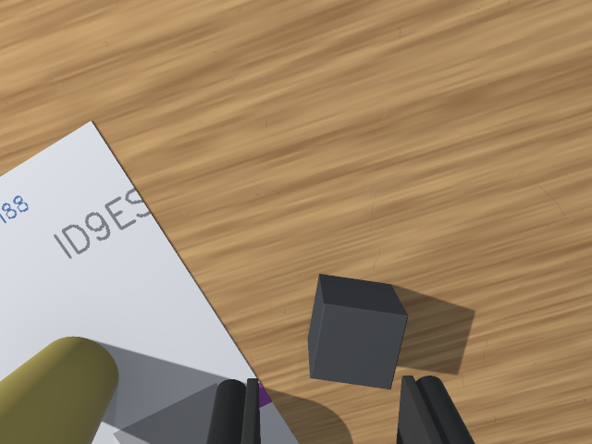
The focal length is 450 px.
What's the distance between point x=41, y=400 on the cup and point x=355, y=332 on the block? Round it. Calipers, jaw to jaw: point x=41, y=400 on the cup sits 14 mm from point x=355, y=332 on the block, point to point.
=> About 14 cm, going by the photo. Is 14 mm a typo?
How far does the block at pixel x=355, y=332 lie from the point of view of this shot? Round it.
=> ~21 cm.
